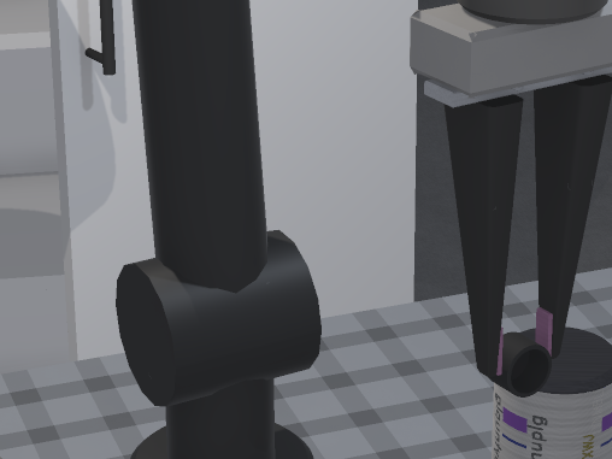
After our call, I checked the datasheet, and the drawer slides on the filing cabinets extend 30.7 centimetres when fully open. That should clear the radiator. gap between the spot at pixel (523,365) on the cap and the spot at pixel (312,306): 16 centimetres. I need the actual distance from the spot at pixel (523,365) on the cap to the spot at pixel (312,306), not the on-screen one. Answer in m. 0.16m
